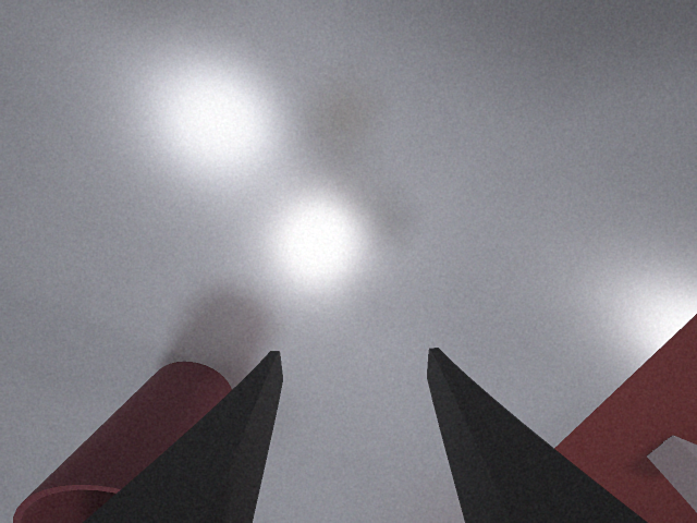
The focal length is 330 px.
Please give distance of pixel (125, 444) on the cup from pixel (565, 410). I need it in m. Around 0.255m.
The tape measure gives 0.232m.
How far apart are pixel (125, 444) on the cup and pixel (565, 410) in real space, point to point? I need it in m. 0.232m.
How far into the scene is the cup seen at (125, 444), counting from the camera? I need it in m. Around 0.128m.
